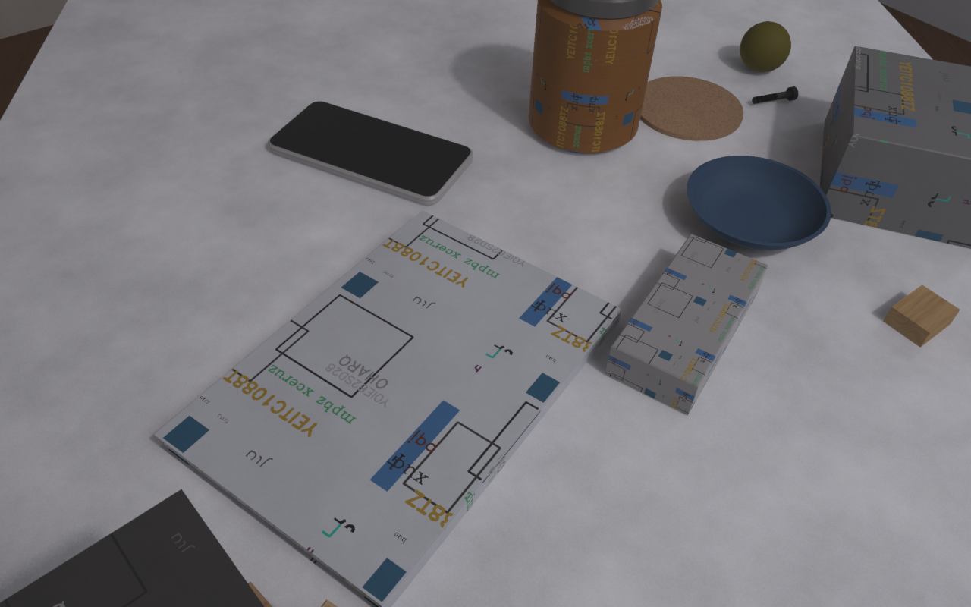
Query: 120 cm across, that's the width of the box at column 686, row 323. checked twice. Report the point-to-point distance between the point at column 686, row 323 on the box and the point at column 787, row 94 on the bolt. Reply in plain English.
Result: Close to 31.6 cm.
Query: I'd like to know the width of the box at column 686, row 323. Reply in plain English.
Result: It looks closer to 5.4 cm, so I'd double-check that 120 cm.
